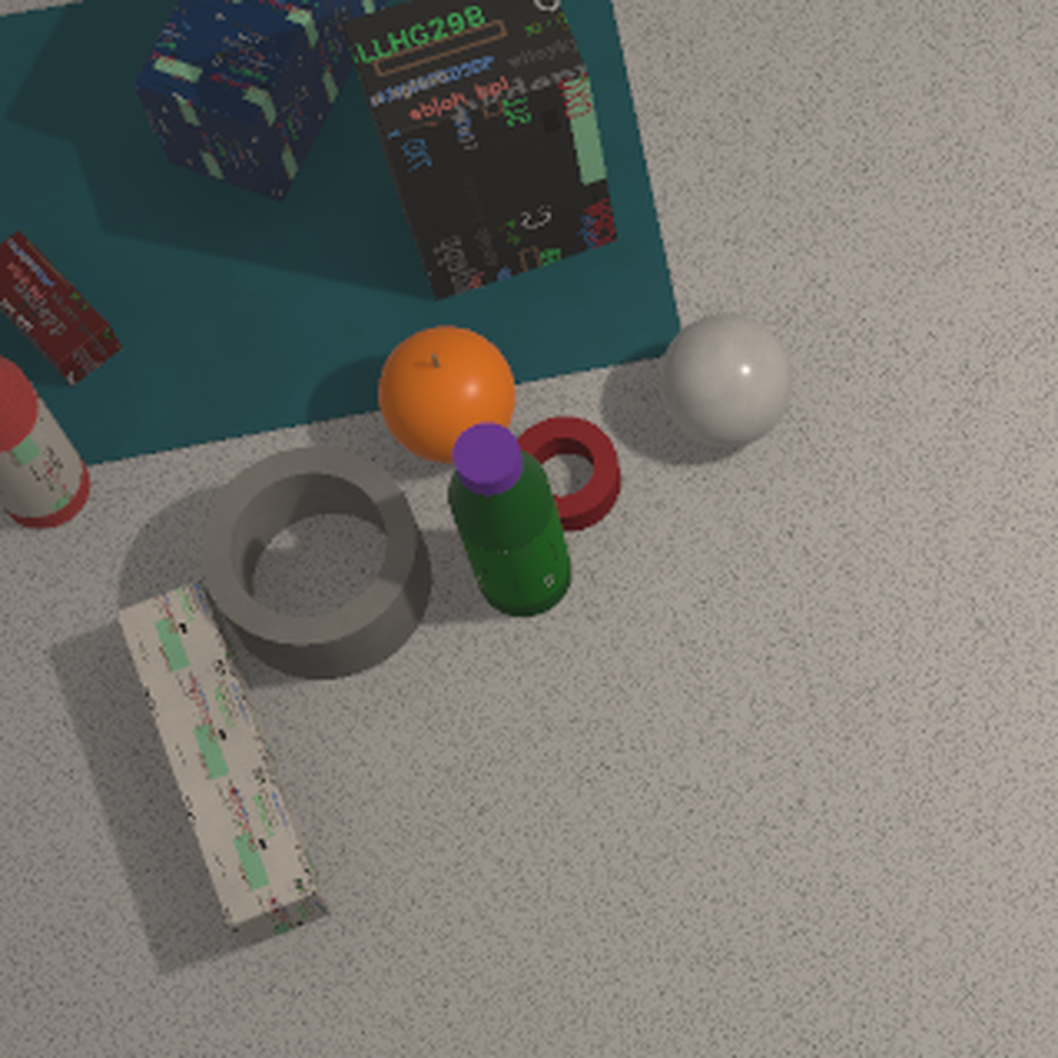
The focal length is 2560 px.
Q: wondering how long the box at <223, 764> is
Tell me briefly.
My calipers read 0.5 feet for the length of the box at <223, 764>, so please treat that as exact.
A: 0.5 feet.
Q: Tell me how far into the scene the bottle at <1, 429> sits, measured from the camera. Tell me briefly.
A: 3.4 feet from the camera.
